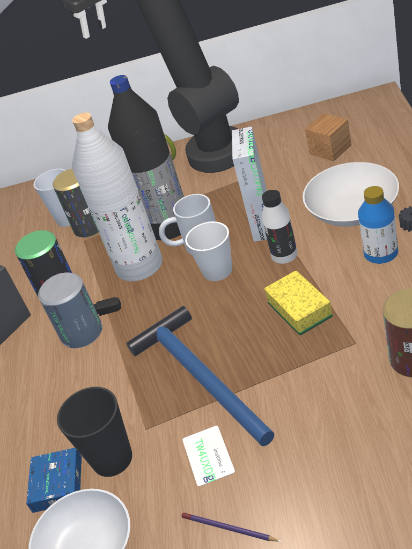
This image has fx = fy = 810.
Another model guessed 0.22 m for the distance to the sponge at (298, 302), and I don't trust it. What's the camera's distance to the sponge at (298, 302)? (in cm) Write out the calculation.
Actual span ≈ 10.0 cm
Endpoints: (277, 280), (320, 324)
Span in pixels = √((320 - 277)² + (324 - 280)²) = 62 px
Distance = focal length × actual span / span in pixels = 810 × 10.0 / 62 = 130.6 cm
